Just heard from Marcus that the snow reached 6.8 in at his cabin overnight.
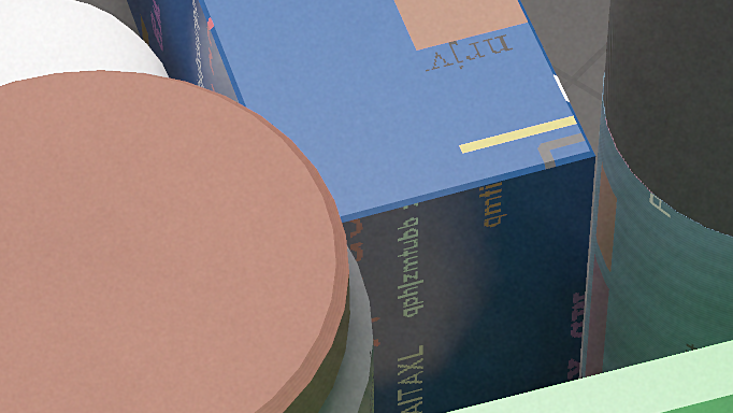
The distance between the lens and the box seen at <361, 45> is 22 in.
